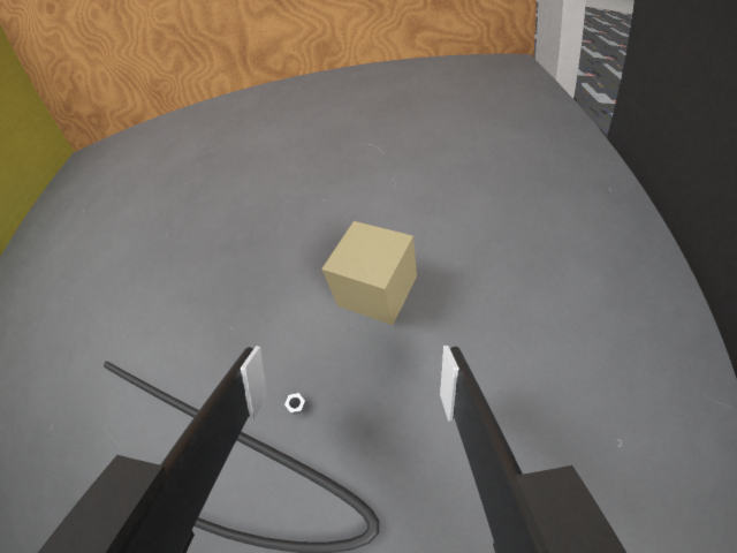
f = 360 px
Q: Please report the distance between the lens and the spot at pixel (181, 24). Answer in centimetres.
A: About 39.1 centimetres.
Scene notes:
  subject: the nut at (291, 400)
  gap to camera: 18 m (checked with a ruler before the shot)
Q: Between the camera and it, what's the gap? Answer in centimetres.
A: I think there's been a mix-up: it looks like 18.5 centimetres, not 18 m.
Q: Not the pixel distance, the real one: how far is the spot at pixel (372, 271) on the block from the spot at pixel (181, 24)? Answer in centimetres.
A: About 49.9 centimetres.
